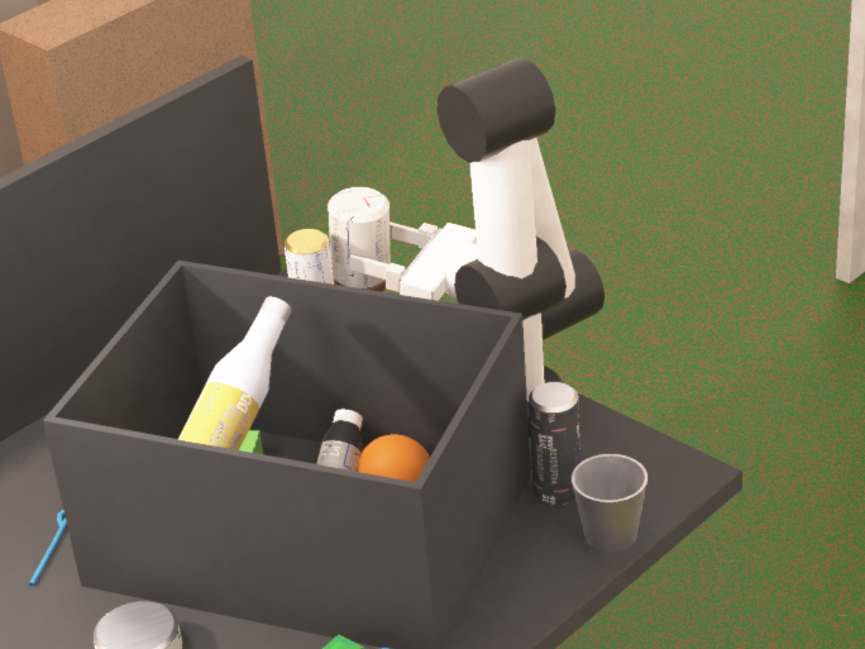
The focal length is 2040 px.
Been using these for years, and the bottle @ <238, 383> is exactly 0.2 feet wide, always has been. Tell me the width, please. 0.2 feet
